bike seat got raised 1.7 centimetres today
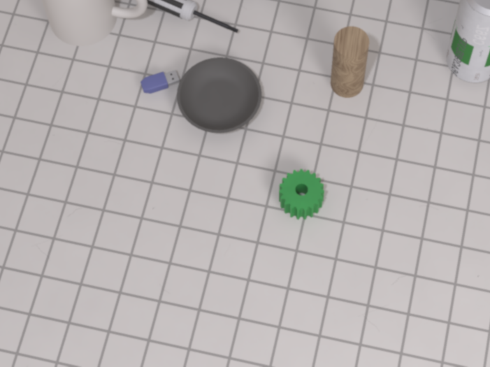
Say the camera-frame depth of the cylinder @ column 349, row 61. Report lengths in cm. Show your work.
Physical size ≈ 3.1 cm
Opposite edges: (332, 60), (365, 63)
Apparent size = sqrt((365 - 332)^2 + (63 - 60)^2) = 33 px
Focal length ≈ 1220 px
Depth = focal length * physical size / apparent size = 1220 * 3.1 / 33 = 114.6 cm
